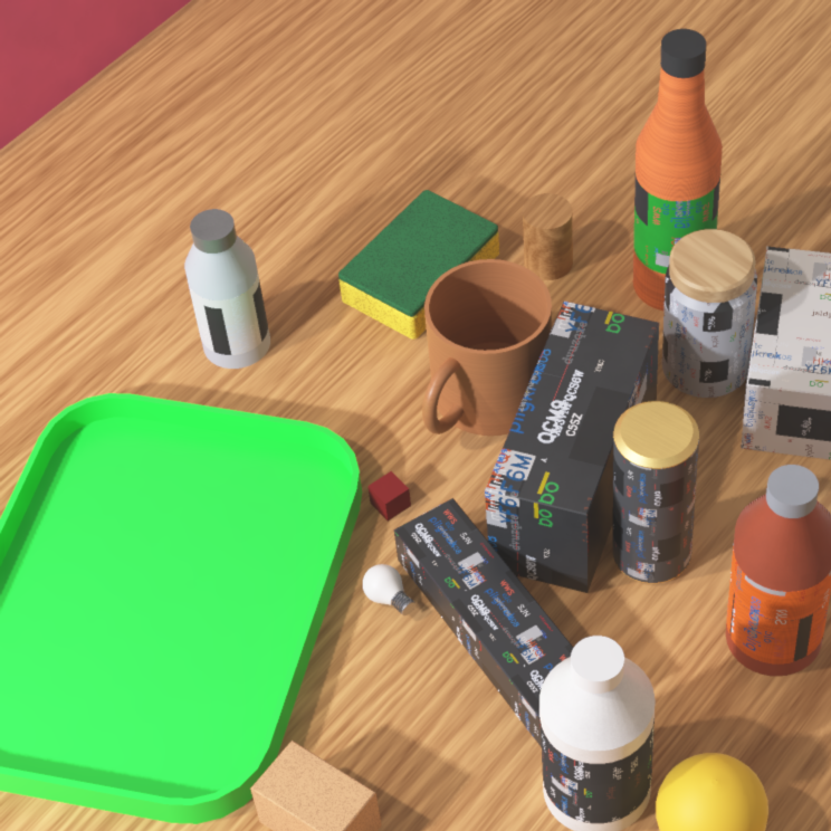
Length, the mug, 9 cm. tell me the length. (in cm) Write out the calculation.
Real size ≈ 9.0 cm (given)
There's nothing to calculate: the length is 9.0 cm.
